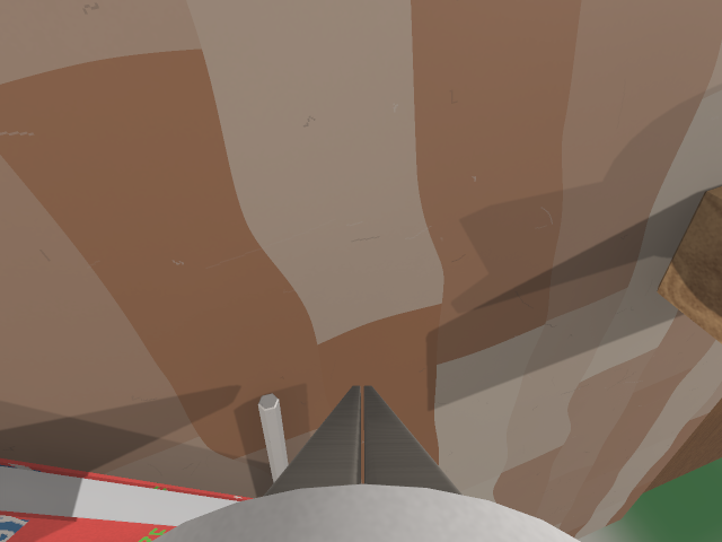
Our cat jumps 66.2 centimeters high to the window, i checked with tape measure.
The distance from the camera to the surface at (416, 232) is 10.1 centimeters.
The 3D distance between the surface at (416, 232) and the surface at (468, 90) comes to 3.2 centimeters.
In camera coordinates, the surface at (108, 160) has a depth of 7 centimeters.
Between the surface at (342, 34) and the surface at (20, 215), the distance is 6.1 centimeters.
